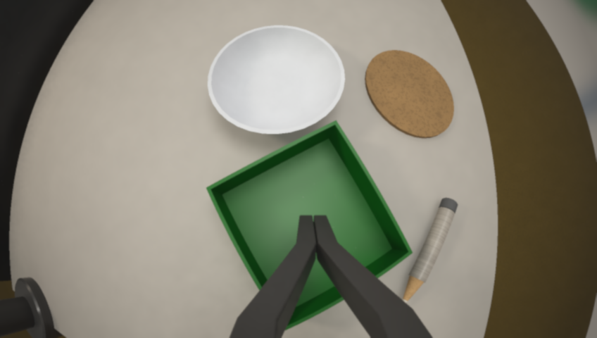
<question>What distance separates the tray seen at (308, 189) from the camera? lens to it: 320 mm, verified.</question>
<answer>320 mm.</answer>
